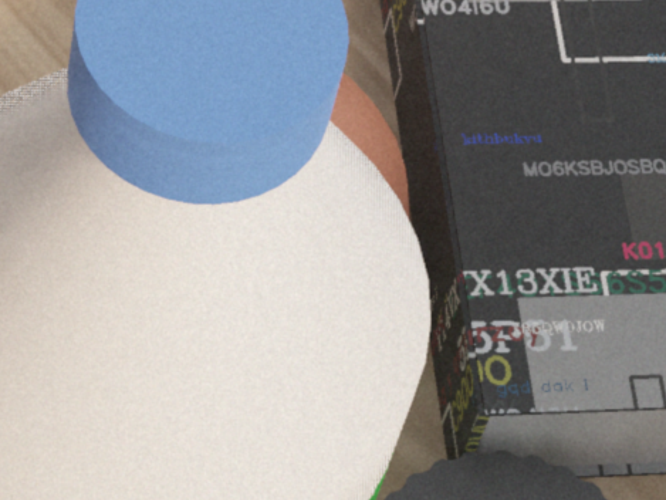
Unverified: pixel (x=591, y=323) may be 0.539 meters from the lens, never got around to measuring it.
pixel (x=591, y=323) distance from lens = 0.516 meters
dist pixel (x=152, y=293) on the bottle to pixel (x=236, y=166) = 0.025 meters
